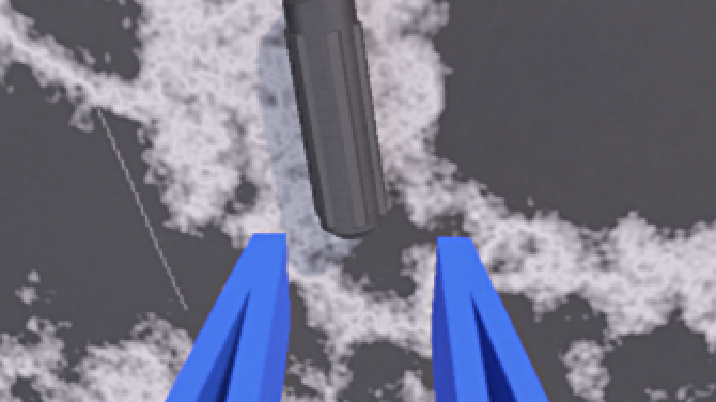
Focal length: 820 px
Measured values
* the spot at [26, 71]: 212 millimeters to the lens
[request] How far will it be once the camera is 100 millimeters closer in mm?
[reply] 112 millimeters.
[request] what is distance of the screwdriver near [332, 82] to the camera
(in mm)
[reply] Approx. 184 millimeters.
